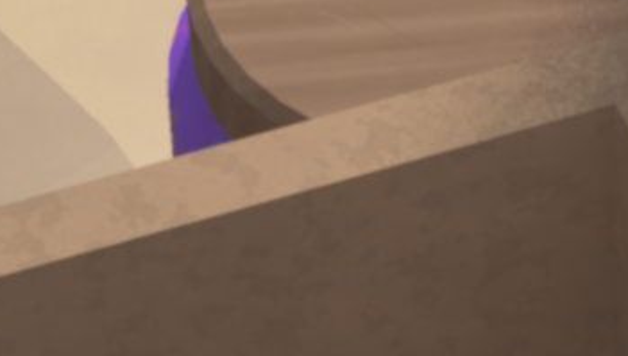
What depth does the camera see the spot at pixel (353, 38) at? 28 inches or so.
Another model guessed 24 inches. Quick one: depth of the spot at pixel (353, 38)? Depth: 28 inches.
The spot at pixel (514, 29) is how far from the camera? The camera is 28 inches from the spot at pixel (514, 29).
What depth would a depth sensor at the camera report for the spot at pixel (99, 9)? Depth: 35 inches.
